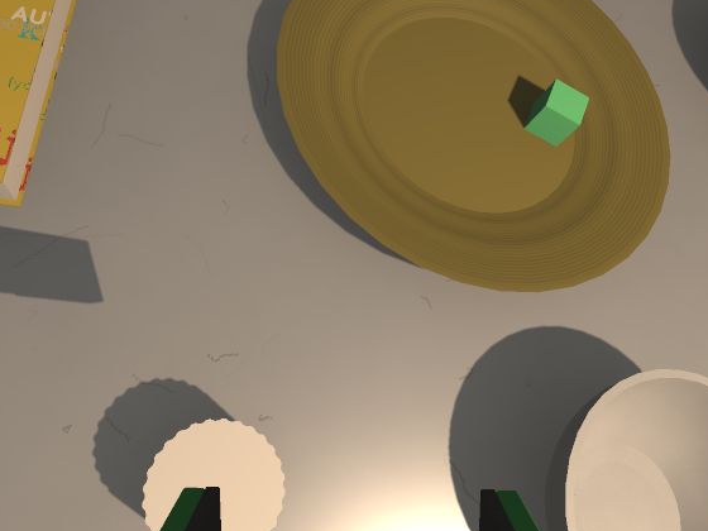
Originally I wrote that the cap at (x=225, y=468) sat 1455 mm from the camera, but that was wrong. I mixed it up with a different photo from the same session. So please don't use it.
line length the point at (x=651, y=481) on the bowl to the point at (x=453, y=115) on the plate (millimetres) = 177
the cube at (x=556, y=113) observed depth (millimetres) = 247
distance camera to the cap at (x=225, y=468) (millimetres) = 155
